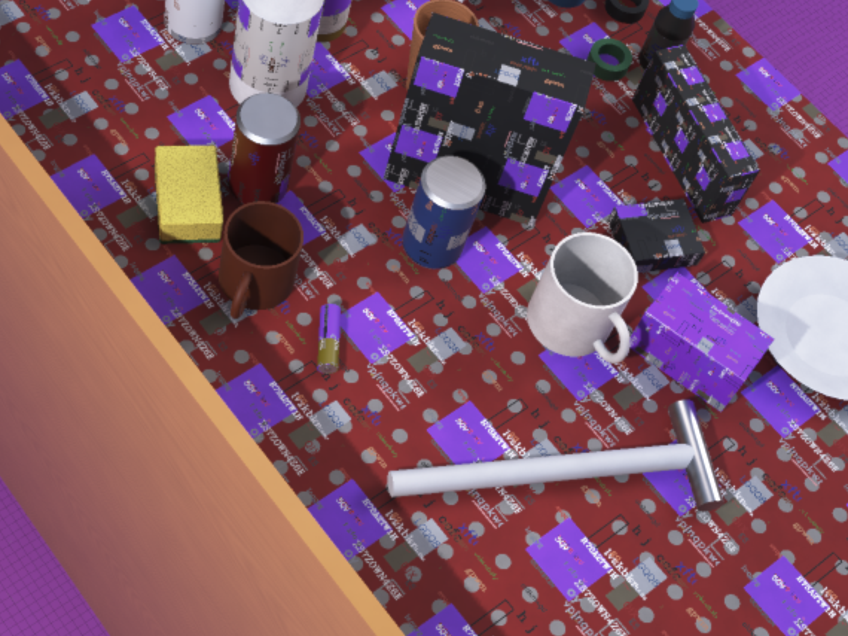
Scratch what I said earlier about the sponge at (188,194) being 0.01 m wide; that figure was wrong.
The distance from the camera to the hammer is 1.53 m.
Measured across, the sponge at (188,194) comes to 0.06 m.
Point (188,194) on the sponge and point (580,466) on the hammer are 0.49 m apart.
